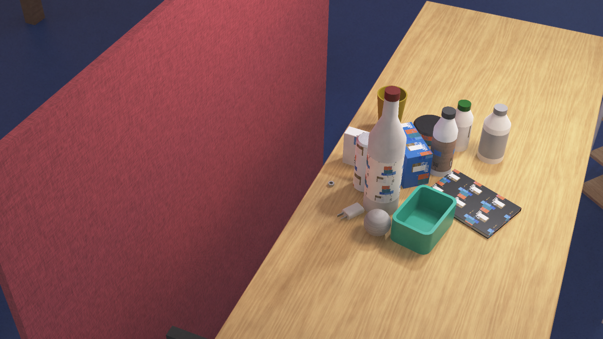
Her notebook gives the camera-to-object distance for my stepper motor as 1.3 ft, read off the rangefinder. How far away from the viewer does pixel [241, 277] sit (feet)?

7.9 ft

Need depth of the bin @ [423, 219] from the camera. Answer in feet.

5.3 ft

